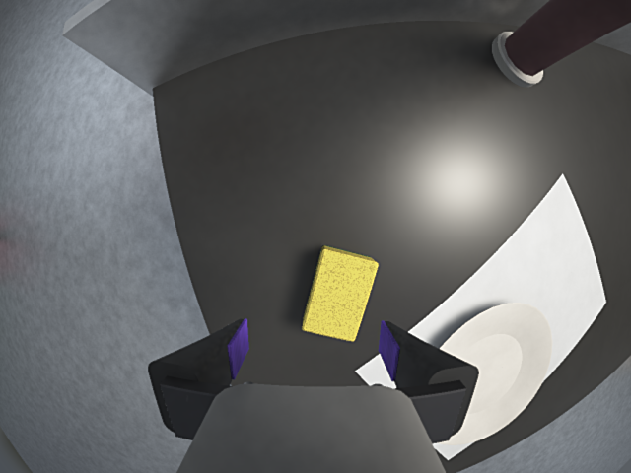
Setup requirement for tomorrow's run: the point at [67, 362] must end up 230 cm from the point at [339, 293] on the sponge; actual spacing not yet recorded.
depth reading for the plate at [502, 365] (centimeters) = 31.6
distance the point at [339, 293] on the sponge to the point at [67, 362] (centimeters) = 174.2
